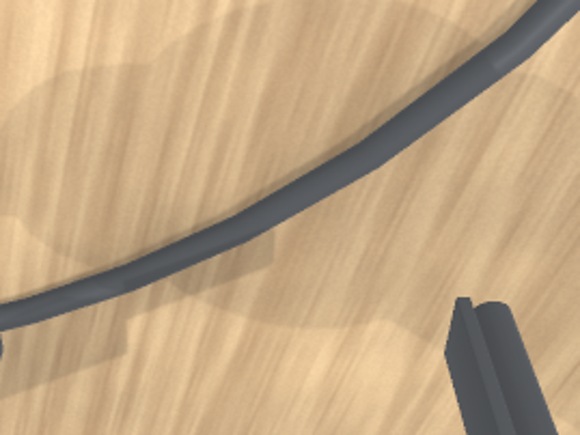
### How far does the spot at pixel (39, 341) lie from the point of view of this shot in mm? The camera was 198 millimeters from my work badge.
215 millimeters.

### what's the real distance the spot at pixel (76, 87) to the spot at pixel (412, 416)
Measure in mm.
125 millimeters.

